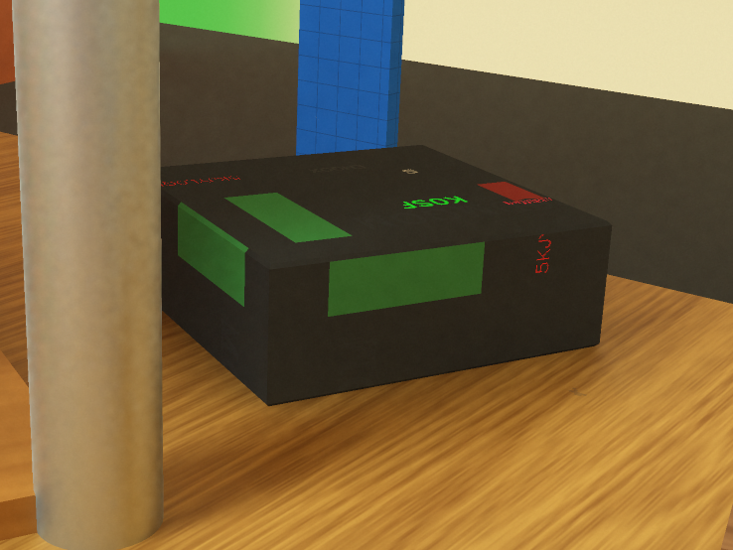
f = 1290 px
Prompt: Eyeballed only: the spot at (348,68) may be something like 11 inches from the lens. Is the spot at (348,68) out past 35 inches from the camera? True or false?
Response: True

